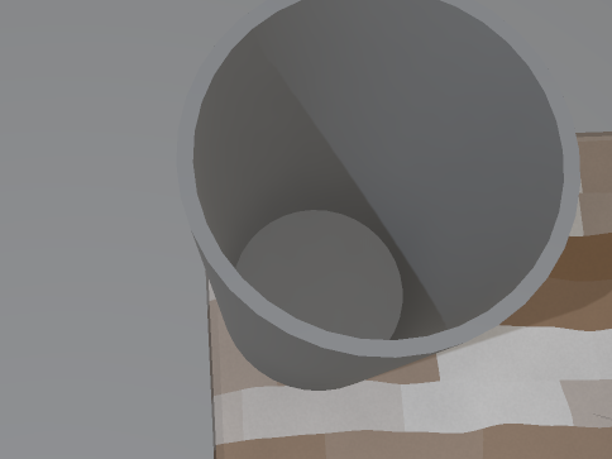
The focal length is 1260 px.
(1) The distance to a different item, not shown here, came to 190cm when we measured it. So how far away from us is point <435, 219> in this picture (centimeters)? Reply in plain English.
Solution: Point <435, 219> has a depth from the camera of 30.1cm.
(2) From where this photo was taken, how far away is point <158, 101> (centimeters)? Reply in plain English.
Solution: The camera sees point <158, 101> at a depth of 131.2cm.
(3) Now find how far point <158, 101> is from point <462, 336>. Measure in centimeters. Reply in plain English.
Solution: As the crow flies, point <462, 336> to point <158, 101> is 111.8cm.
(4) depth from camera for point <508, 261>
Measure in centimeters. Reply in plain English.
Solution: Seen from the camera, point <508, 261> lies at a depth of 24.7cm.
